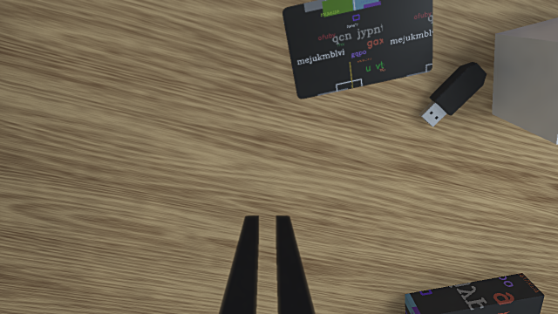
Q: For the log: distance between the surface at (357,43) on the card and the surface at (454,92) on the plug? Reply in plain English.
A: Somewhere around 6.9 centimetres.
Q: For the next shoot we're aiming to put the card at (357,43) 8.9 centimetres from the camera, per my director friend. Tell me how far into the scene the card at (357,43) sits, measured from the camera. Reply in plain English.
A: I'd estimate 19.5 centimetres.
